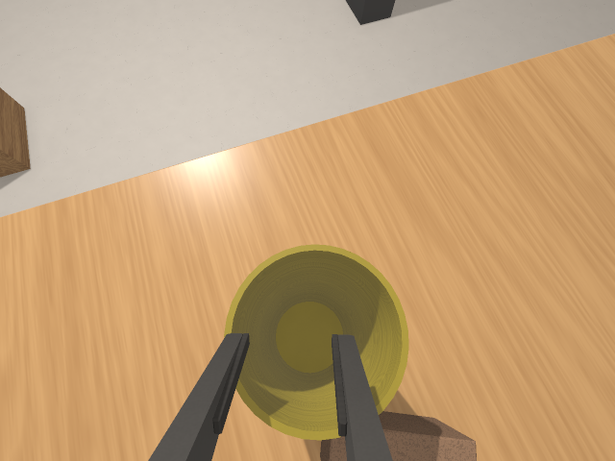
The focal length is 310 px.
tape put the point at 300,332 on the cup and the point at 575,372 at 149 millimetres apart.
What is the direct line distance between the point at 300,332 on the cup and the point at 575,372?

The answer is 149 millimetres.

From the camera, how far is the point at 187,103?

The camera is 902 millimetres from the point at 187,103.

